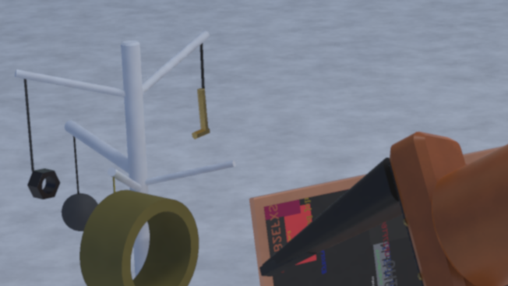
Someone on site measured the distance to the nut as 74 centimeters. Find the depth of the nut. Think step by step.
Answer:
Depth ≈ 74.0 cm, as given
There's nothing to calculate: the depth is 74.0 cm.
